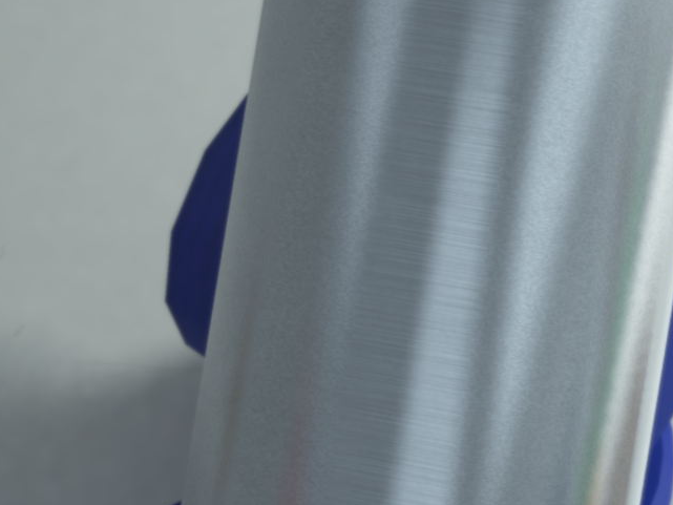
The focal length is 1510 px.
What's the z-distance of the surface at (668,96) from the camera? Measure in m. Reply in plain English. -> Approximately 0.225 meters.
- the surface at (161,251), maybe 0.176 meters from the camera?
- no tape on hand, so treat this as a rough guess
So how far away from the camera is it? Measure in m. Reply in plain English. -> 0.516 meters from the camera.
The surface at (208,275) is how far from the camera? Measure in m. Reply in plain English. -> Around 0.363 meters.
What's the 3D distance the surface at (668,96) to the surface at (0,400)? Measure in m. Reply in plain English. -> roughly 0.301 meters
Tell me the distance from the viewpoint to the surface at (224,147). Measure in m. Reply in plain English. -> Close to 0.358 meters.
